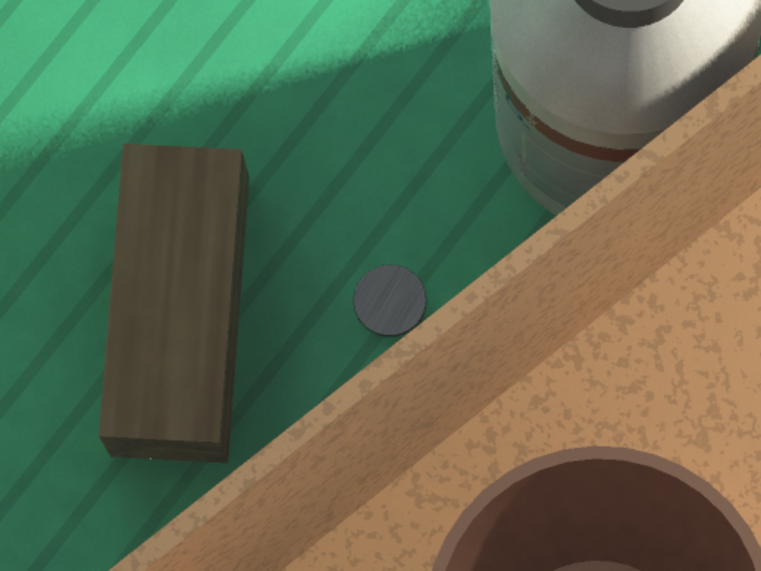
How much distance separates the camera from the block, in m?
Approximately 1.02 m.
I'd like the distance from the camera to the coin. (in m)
Approximately 1.045 m.
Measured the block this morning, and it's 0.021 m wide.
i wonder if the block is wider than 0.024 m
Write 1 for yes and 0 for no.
0
